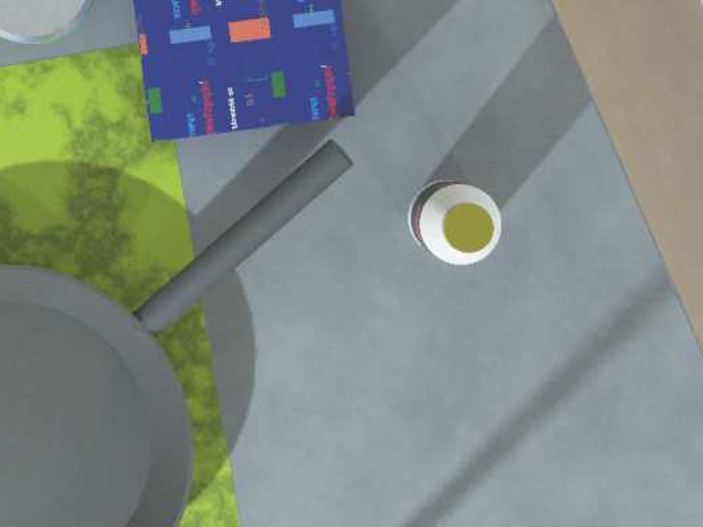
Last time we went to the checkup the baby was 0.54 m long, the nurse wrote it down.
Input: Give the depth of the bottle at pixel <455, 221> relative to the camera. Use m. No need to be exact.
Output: 1.5
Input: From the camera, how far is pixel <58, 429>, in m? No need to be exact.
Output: 1.6
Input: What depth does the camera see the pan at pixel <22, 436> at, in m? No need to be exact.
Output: 1.6
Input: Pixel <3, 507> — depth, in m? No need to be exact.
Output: 1.6
